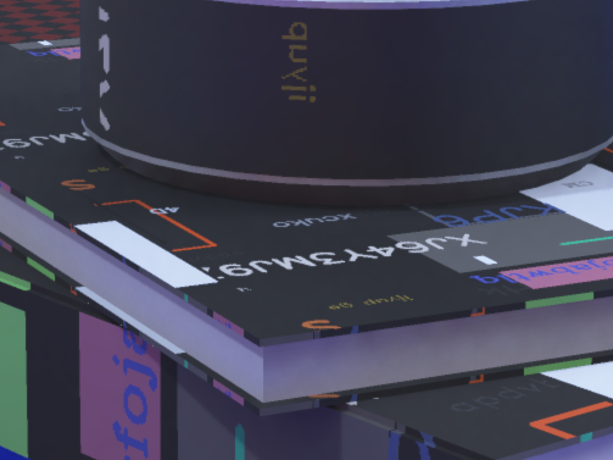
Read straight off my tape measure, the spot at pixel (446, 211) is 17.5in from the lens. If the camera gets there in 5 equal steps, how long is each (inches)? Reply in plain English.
That would be 3.5in.
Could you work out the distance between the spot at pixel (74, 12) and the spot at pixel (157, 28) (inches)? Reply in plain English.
The vector from the spot at pixel (74, 12) to the spot at pixel (157, 28) has a length of 191.5in.
